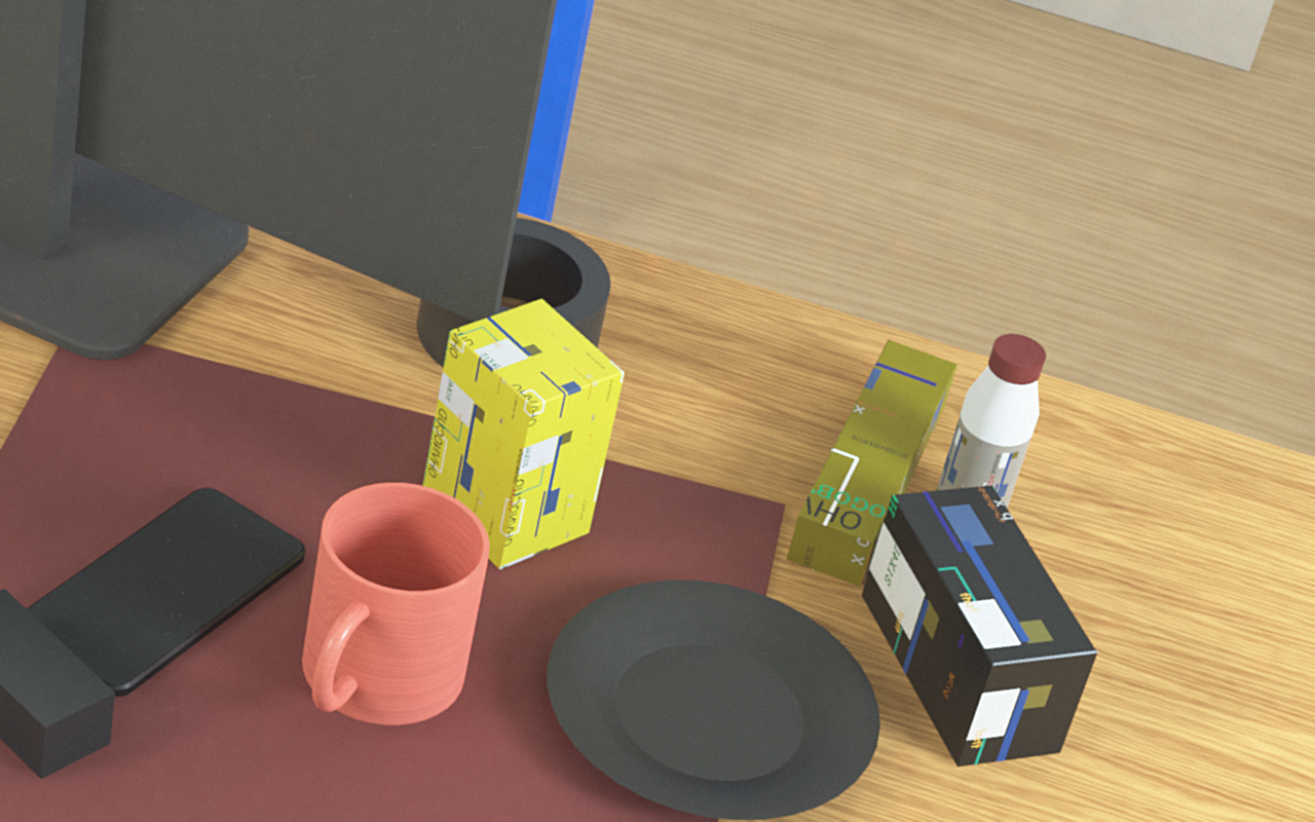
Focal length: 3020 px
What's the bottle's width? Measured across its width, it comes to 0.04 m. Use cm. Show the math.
True size ~ 4.0 cm, as given
So the width is 4.0 cm.
